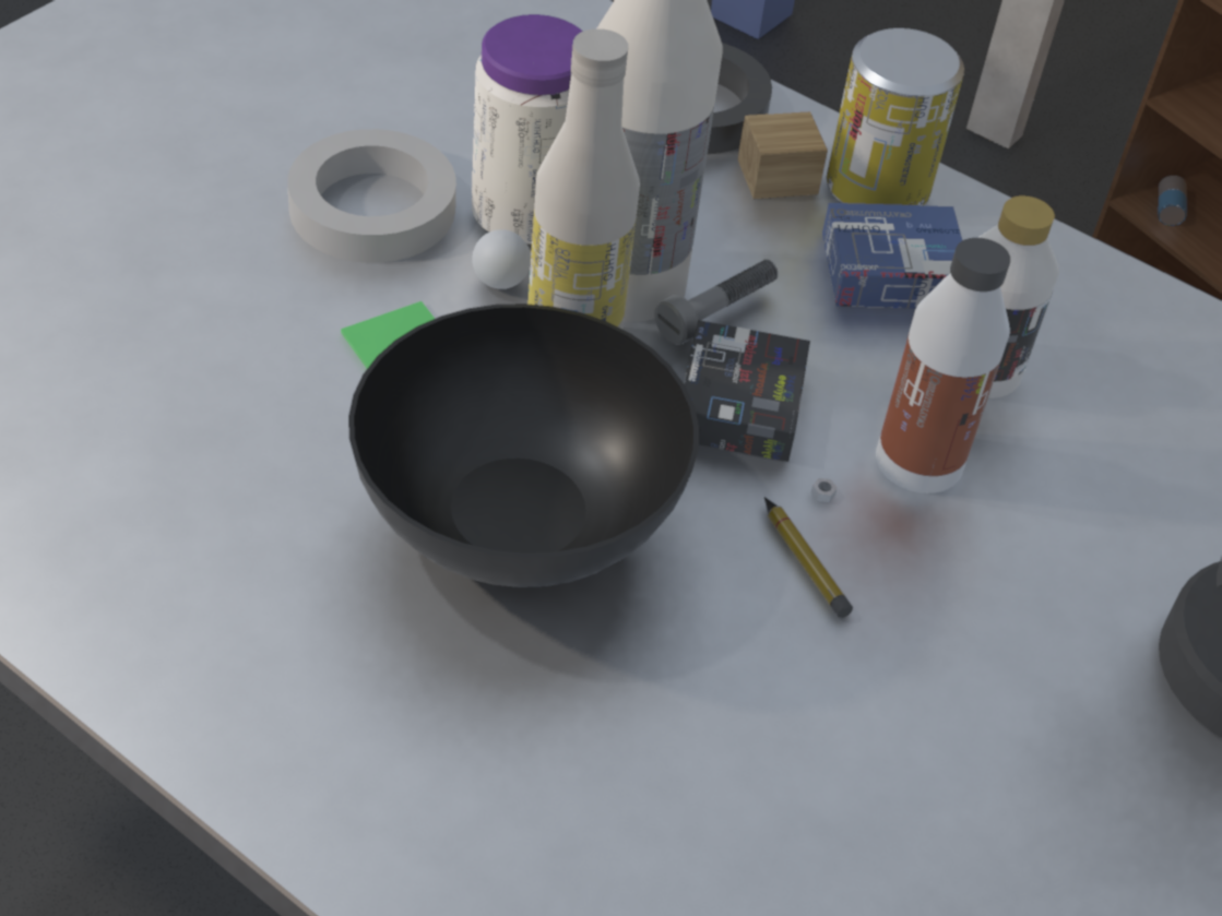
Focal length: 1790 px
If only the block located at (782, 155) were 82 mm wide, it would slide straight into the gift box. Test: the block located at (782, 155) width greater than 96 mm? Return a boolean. false
